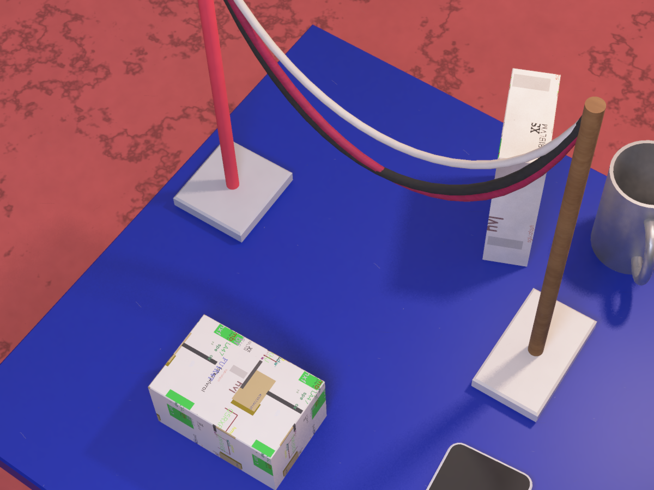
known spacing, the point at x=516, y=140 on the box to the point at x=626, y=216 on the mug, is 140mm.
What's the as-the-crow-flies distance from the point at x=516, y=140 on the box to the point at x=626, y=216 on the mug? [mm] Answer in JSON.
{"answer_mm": 140}

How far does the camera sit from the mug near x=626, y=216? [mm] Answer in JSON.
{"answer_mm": 1234}

